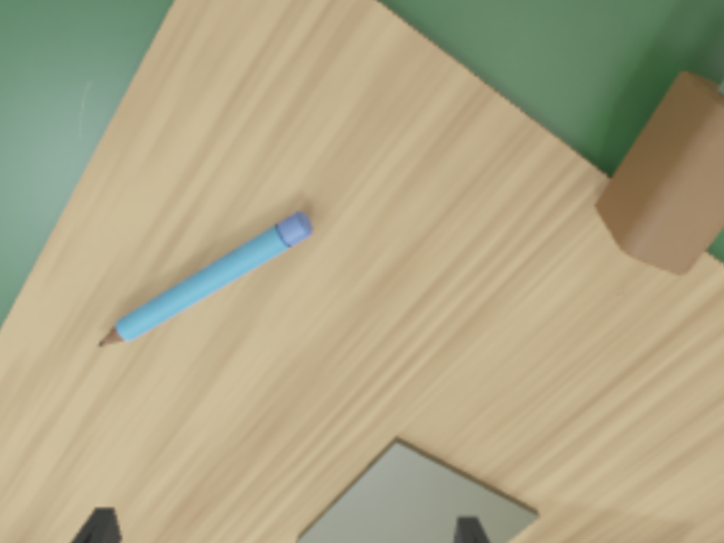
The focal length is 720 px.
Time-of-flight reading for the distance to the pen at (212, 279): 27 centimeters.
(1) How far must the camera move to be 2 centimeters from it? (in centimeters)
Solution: That would be 25 centimeters.
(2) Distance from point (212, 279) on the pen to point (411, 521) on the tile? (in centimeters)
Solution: I get 16 centimeters.
